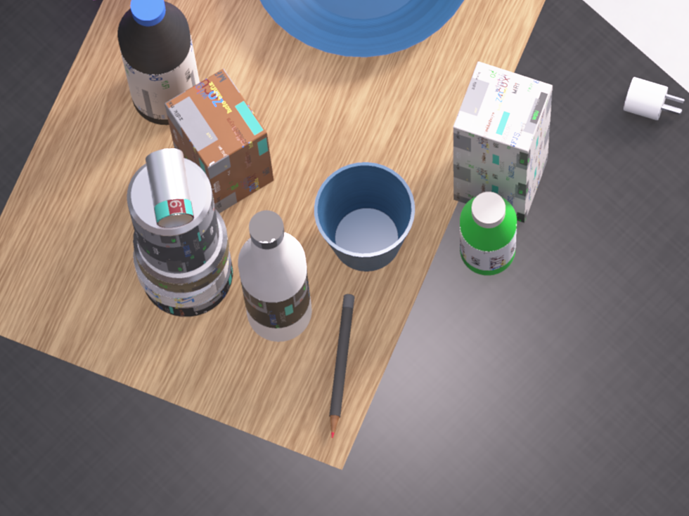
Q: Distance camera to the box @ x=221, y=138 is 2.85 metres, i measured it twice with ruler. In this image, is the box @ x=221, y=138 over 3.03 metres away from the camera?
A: Nope.
